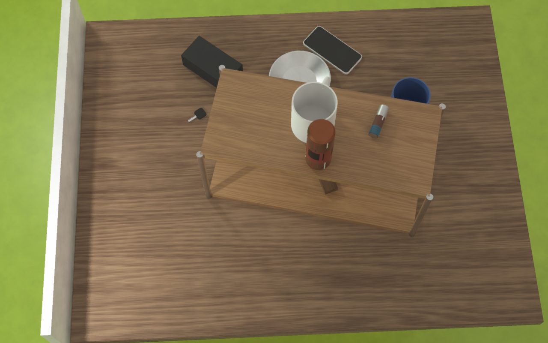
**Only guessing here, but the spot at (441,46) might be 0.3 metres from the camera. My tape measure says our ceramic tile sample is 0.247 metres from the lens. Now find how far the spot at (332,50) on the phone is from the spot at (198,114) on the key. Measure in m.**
0.37

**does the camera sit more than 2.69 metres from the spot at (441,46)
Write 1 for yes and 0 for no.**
0

